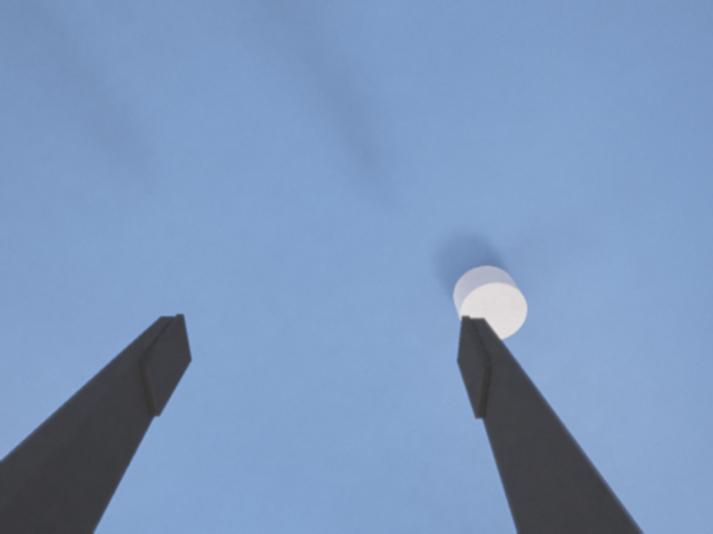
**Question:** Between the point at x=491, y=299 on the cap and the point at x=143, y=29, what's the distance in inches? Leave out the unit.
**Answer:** 5.3

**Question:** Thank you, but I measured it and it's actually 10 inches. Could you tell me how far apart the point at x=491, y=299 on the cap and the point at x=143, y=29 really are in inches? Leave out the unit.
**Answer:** 10

